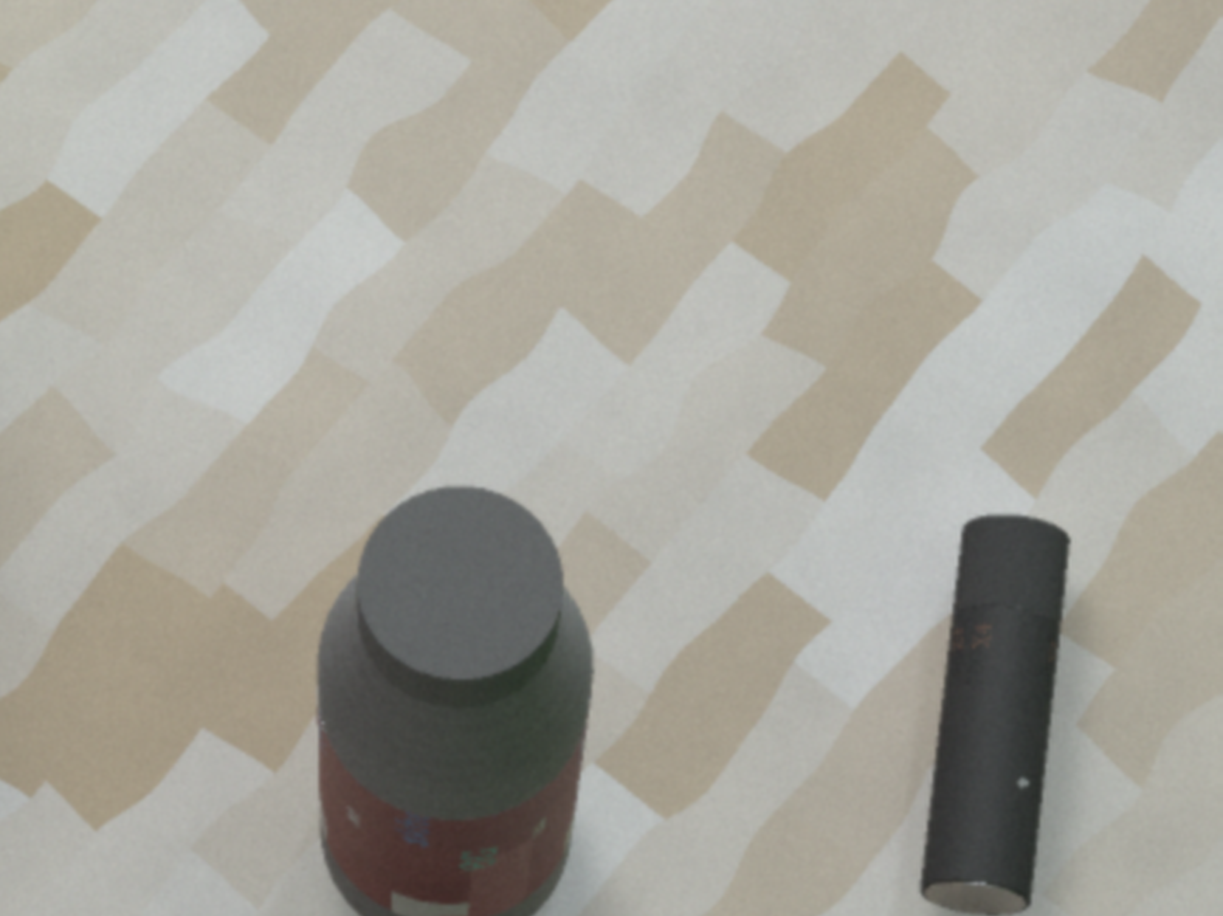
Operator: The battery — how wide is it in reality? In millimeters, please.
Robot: Roughly 18 millimetres
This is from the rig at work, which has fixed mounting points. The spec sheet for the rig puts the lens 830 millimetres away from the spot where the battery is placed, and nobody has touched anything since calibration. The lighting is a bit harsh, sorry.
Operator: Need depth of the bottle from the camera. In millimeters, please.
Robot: Roughly 744 millimetres
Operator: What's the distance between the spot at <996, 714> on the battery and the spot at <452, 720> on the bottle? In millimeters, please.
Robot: Roughly 125 millimetres
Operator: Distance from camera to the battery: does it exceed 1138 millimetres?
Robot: No
